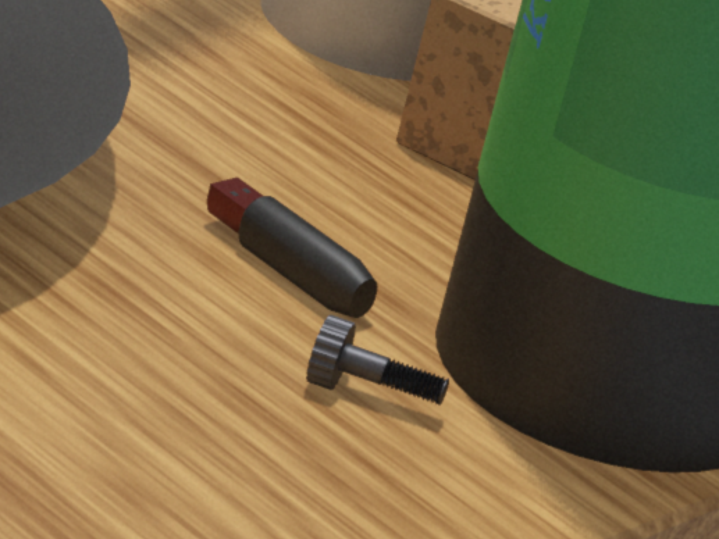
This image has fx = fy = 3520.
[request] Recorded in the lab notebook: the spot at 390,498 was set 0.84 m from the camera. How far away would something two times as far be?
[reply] 1.68 m
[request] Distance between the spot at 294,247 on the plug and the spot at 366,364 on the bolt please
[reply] 0.053 m
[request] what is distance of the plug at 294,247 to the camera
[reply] 0.911 m
